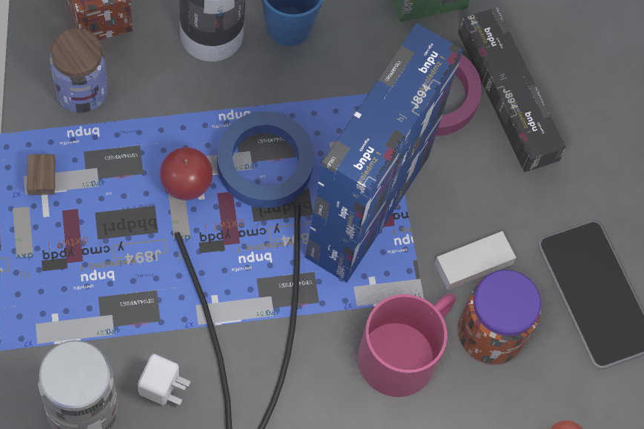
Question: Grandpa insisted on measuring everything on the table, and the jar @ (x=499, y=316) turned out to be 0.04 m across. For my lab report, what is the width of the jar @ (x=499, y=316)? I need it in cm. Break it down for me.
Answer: Physical size ≈ 4.0 cm (from the question)
No estimate is needed, so the answer is 4.0 cm.
